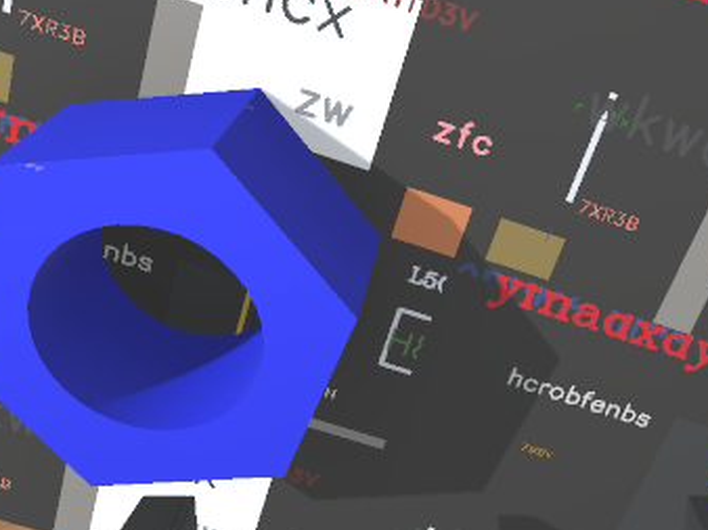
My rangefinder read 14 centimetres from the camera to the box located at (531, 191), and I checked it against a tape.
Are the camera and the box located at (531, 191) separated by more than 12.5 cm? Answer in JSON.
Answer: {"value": true}
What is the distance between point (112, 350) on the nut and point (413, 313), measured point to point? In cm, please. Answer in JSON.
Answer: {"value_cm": 4.3}
